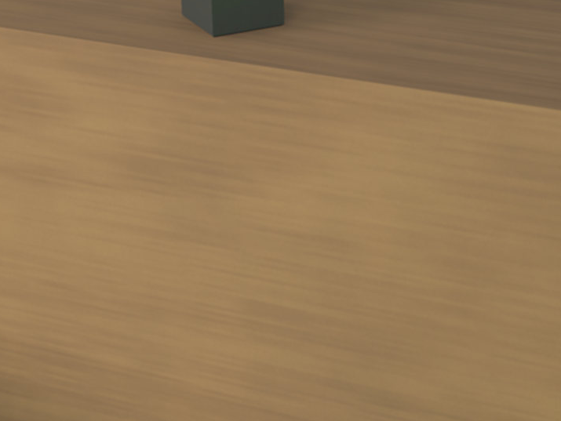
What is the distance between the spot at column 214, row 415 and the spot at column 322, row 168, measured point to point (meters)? approx. 0.112 m
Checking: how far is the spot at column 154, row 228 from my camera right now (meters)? approx. 0.604 m
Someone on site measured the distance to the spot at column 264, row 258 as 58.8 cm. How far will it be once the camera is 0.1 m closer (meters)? 0.488 m
